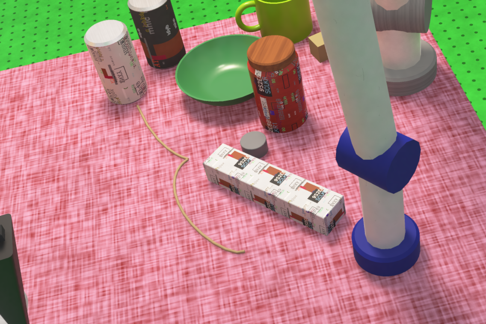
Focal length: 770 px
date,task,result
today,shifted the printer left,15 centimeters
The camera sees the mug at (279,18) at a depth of 124.5 centimeters.
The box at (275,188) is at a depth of 101.1 centimeters.
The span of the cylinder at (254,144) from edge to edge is 3.6 centimeters.
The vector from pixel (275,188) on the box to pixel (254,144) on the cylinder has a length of 11 centimeters.
